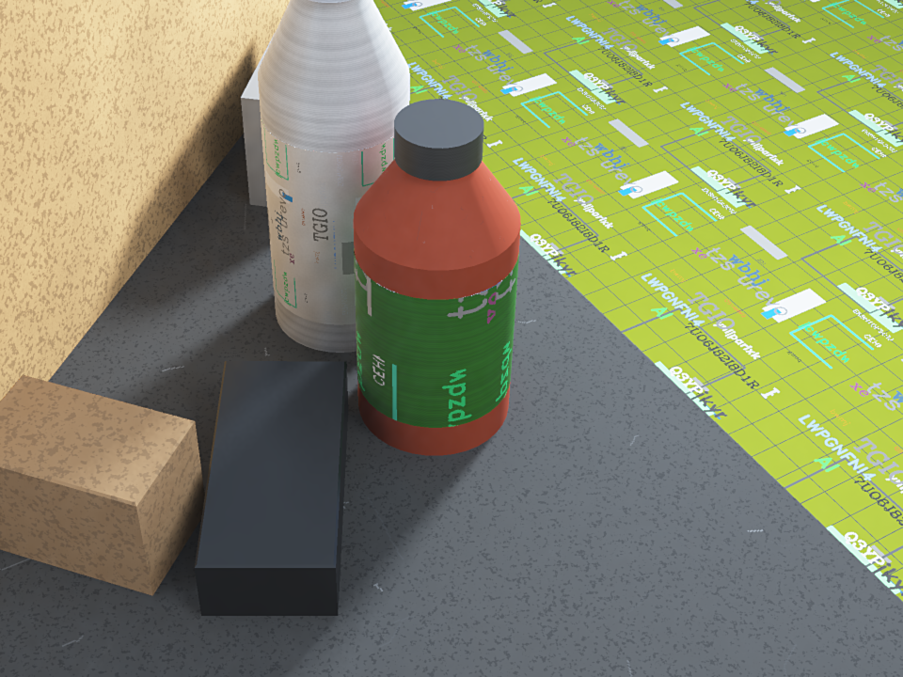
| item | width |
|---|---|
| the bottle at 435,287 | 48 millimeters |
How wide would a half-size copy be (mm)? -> 24 millimeters
